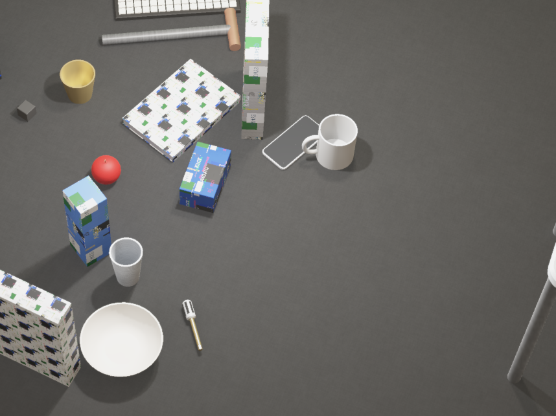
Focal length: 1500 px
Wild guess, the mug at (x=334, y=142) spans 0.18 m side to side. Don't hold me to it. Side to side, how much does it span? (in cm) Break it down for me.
Depth: about 336.2 cm
Endpoints: (318, 161), (354, 122)
Span in the image = sqrt((354 - 318)^2 + (161 - 122)^2) = 53 px
True span = depth * span in the image / focal length = 336.2 * 53 / 1500 = 11.9 cm
